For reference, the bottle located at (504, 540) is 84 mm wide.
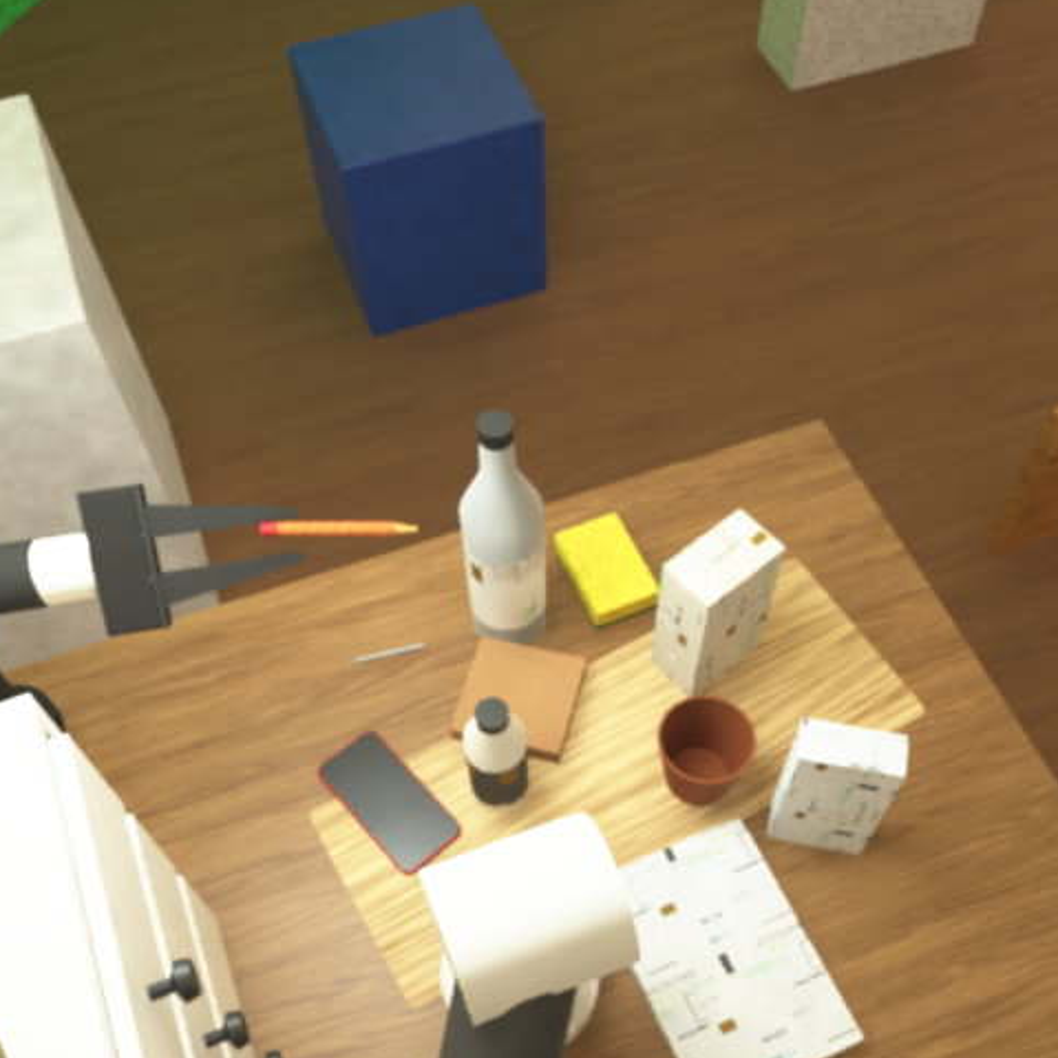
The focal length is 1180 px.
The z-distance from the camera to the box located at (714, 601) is 1225 mm.
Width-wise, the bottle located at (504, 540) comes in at 84 mm.
